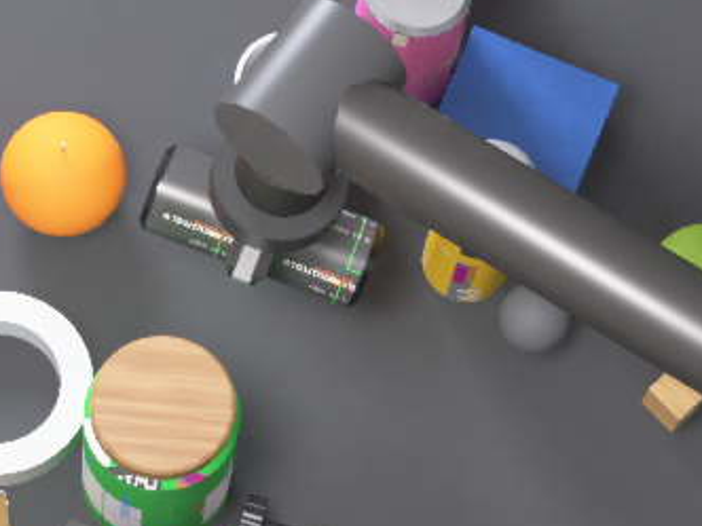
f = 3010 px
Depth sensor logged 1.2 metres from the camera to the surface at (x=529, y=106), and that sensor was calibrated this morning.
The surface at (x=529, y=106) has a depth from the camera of 1.2 metres.
